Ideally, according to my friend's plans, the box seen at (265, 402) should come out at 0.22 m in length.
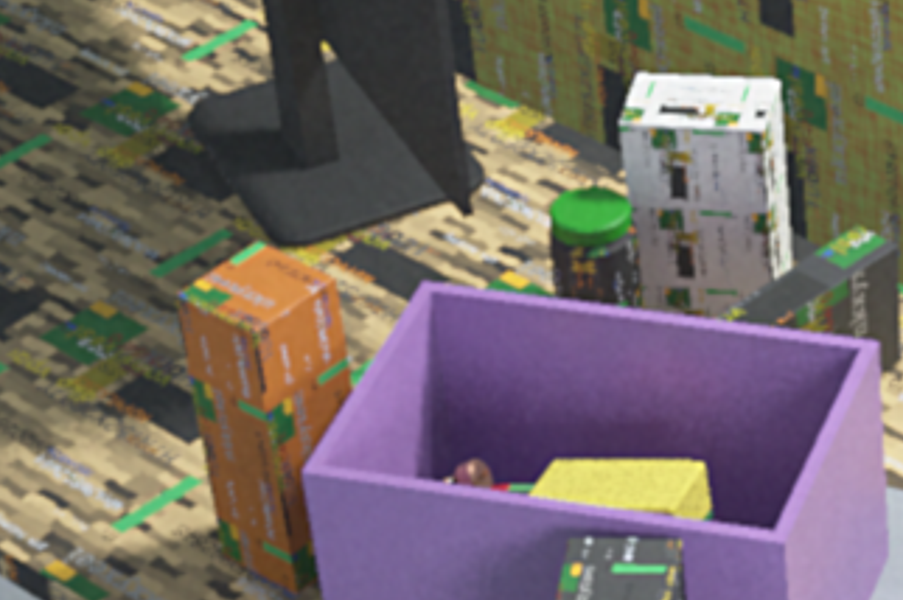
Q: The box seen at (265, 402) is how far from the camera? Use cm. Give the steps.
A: Actual size ≈ 22.3 cm
Edges: (248, 250), (309, 583)
Size in pixels = √((309 − 248)² + (583 − 250)²) = 339 px
Focal length ≈ 3850 px
Distance = focal length × actual size / size in pixels = 3850 × 22.3 / 339 = 253.3 cm
